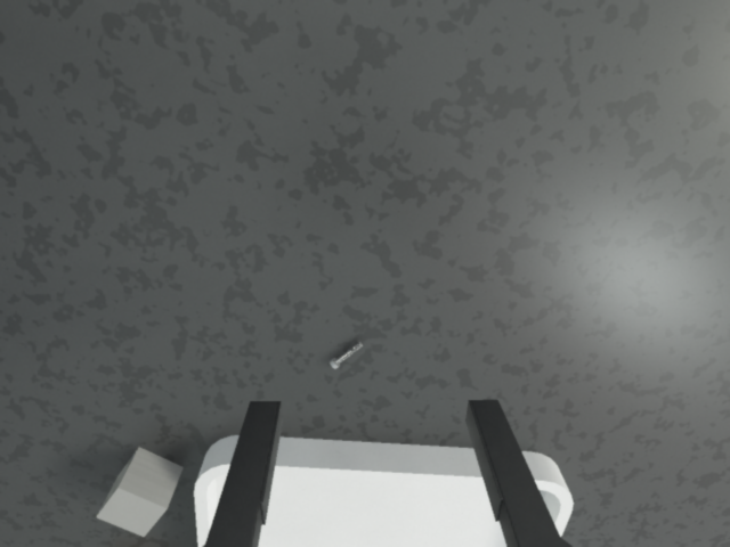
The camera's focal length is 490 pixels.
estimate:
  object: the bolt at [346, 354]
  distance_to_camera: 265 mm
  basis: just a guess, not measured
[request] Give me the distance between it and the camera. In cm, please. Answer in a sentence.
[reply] The distance between the lens and the bolt at [346, 354] is 27 cm.
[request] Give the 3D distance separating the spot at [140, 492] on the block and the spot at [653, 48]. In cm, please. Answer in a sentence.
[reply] Taking depth into account, the spot at [140, 492] on the block and the spot at [653, 48] are 34.2 cm apart.
